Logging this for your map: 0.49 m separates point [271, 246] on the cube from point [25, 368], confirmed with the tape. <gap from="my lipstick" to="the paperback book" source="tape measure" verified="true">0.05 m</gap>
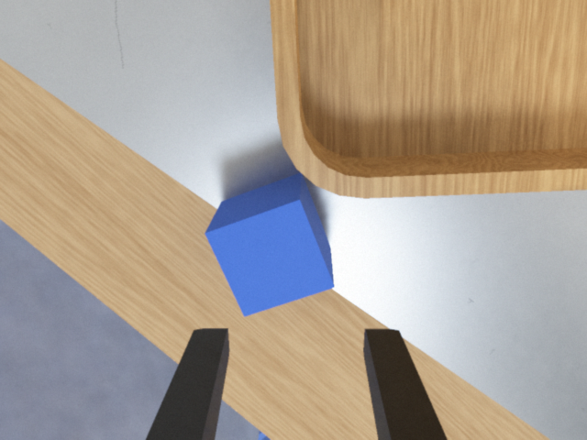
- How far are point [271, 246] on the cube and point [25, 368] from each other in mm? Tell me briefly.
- Straight-line distance, point [271, 246] on the cube to point [25, 368]: 490mm.
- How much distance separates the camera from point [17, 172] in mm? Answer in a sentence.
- The camera depth at point [17, 172] is 254mm.
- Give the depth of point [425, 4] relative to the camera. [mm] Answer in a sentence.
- Point [425, 4] is at a depth of 217mm.
